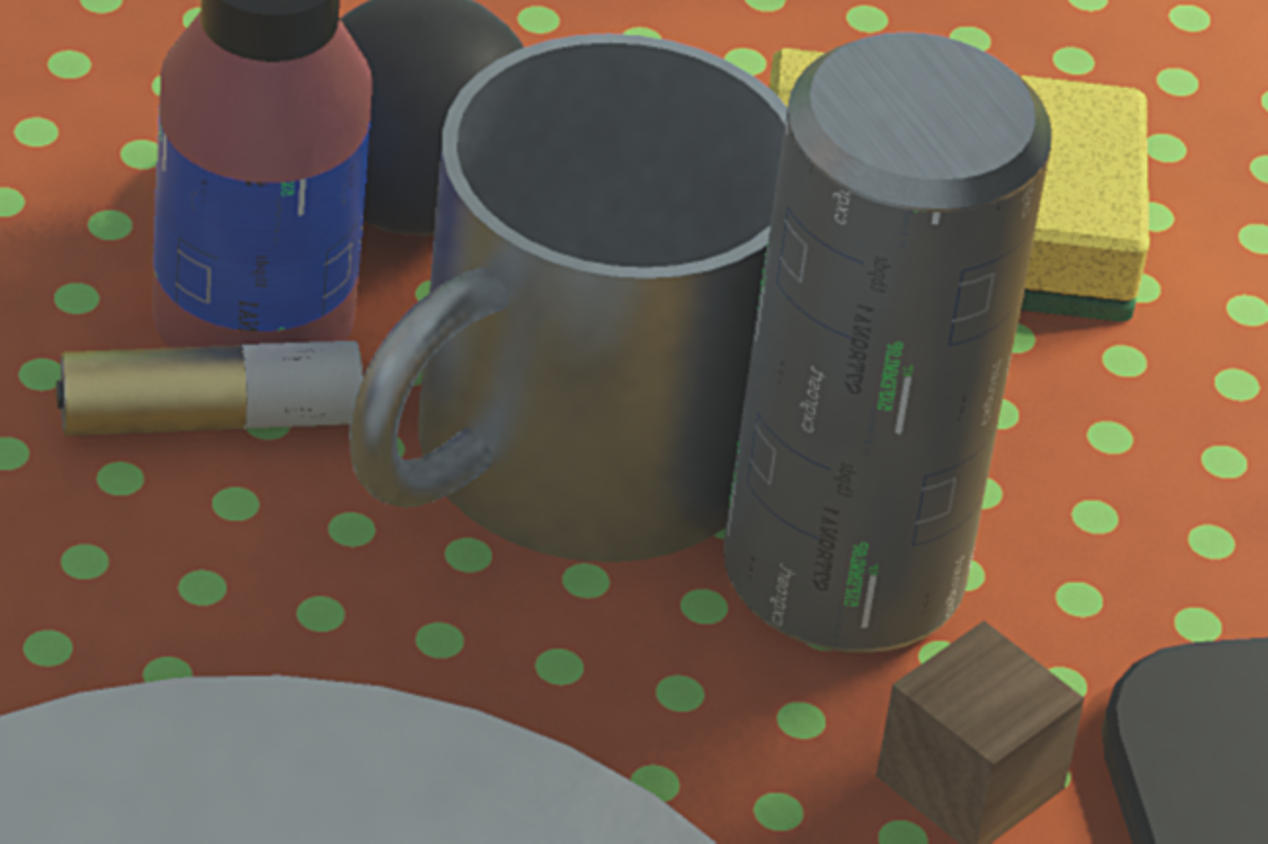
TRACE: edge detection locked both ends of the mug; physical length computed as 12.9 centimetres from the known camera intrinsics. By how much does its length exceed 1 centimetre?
11.9 centimetres.
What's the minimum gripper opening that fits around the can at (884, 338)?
6 centimetres.
